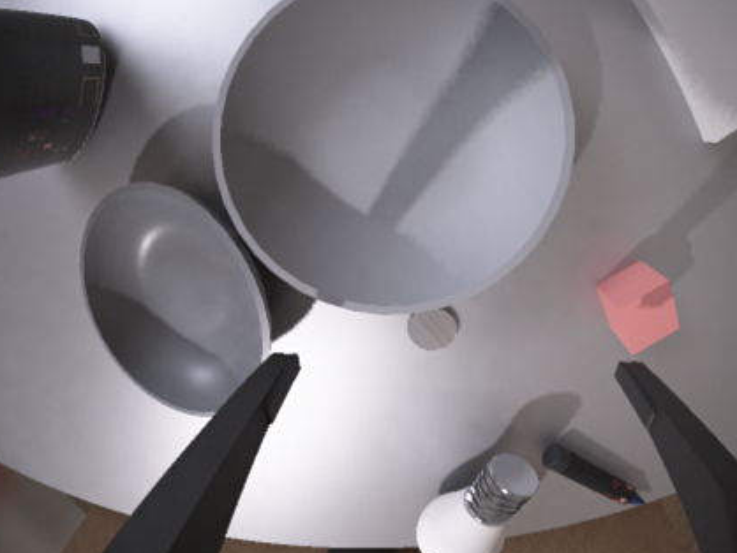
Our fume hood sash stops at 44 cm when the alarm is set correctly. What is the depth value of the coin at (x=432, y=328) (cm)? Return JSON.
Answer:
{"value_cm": 13.9}
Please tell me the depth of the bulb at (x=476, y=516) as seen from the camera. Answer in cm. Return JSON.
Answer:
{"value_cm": 13.4}
